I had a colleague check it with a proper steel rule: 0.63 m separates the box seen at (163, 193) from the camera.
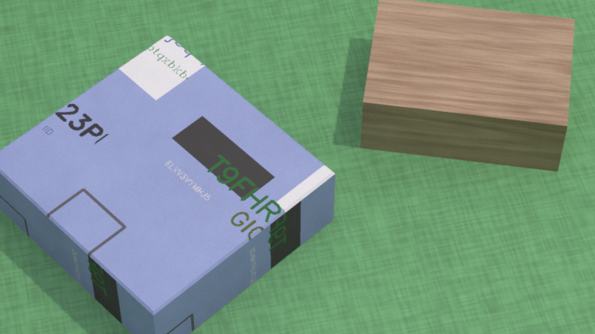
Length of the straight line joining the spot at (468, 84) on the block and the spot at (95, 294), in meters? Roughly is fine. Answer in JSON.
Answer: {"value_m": 0.16}
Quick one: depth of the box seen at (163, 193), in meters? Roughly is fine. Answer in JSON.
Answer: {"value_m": 0.63}
